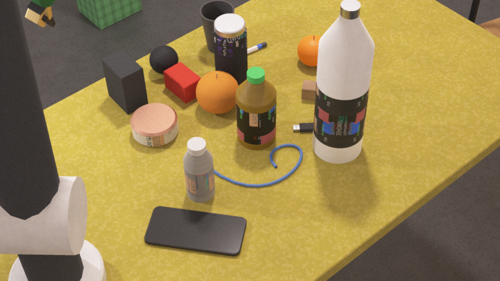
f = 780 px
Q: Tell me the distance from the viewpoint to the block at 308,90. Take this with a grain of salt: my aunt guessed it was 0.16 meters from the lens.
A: 1.46 meters
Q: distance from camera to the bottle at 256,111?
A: 1.32 meters
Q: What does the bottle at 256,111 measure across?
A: 0.07 meters
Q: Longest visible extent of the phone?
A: 0.16 meters
